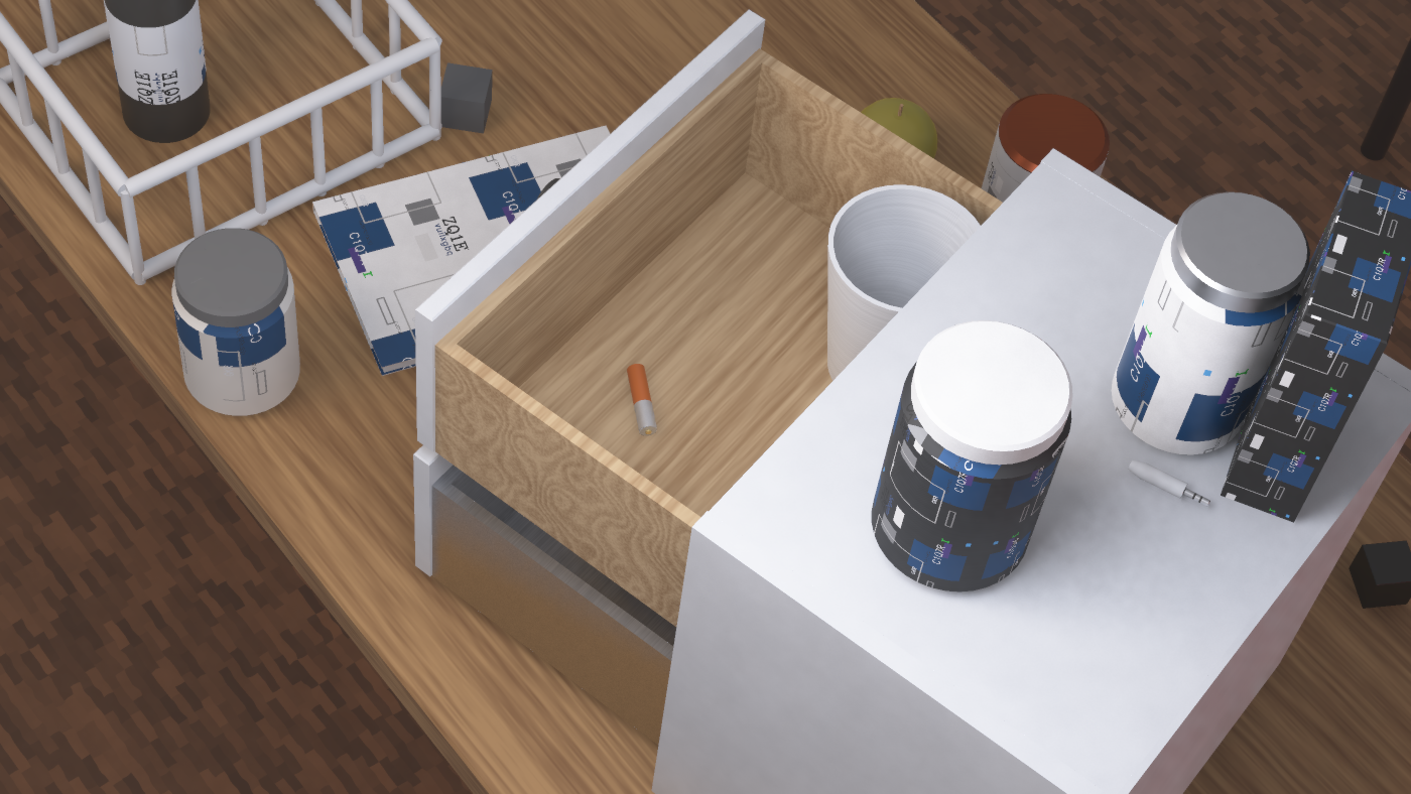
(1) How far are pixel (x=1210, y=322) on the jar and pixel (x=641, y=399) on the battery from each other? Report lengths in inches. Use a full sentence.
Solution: Measured point to point, pixel (x=1210, y=322) on the jar and pixel (x=641, y=399) on the battery are 14.5 in apart.
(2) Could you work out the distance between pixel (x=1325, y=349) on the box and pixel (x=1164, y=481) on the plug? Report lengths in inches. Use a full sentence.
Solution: Measured in 3D, the distance from pixel (x=1325, y=349) on the box to pixel (x=1164, y=481) on the plug is 5.4 in.
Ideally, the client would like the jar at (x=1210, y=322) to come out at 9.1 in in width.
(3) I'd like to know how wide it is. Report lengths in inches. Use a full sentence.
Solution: The width across the jar at (x=1210, y=322) works out to 2.7 in.
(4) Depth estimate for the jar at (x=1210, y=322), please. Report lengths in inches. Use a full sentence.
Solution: In camera coordinates, the jar at (x=1210, y=322) has a depth of 47 in.
